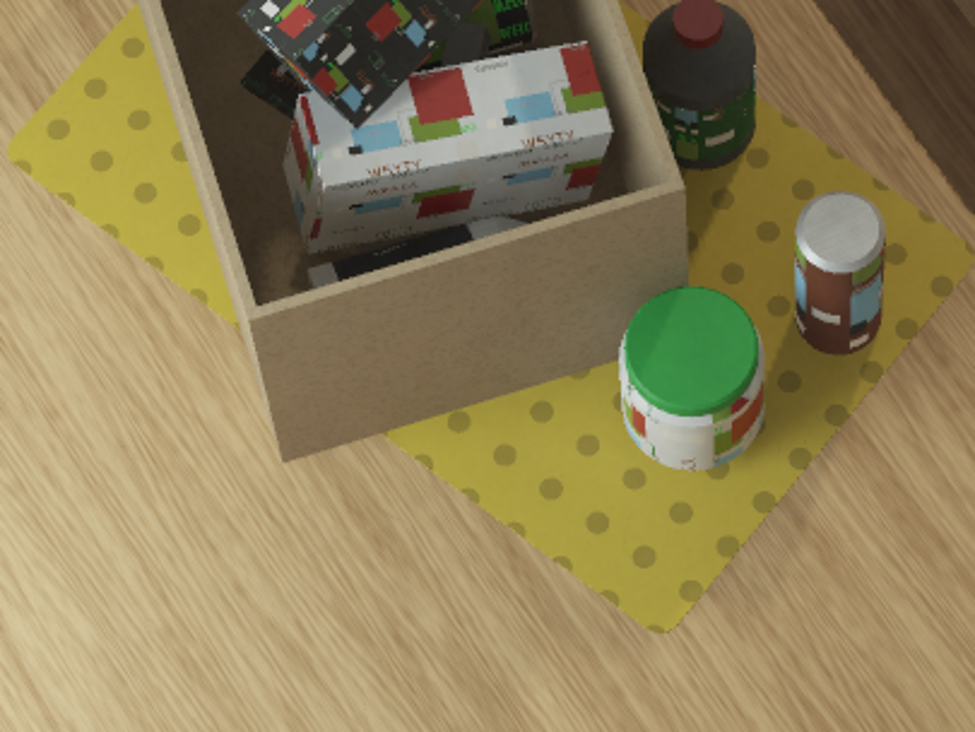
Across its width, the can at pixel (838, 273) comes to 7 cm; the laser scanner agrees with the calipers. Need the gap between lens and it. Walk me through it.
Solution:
Physical size: about 7.0 cm, as given
Edge pixels: (795, 273), (882, 273)
Size in the image = 882 - 795 = 87 px
Focal length: about 5010 px
Depth = focal length * physical size / size in the image = 5010 * 7.0 / 87 = 403.1 cm
